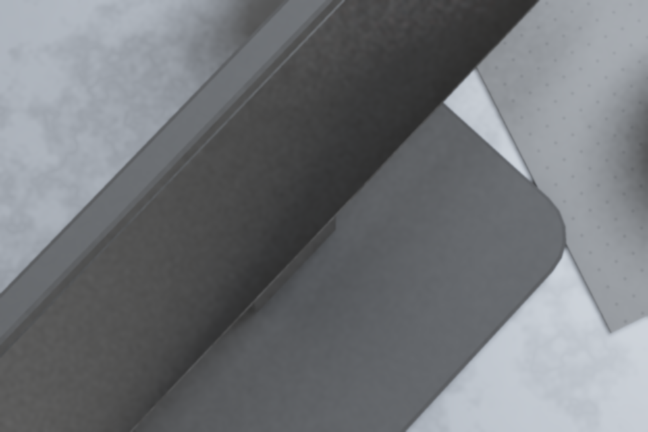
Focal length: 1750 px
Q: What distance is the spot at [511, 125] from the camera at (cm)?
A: 86.7
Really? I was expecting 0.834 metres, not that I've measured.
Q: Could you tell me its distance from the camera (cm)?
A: 86.7
